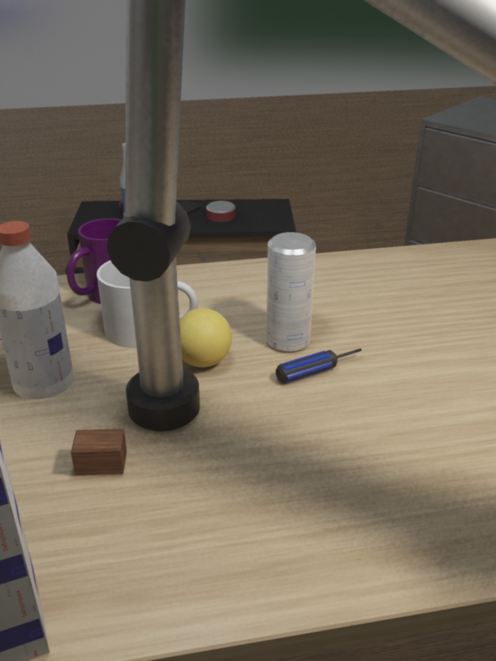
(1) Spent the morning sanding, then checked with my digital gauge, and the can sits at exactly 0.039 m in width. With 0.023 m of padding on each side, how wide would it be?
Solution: 0.085 m
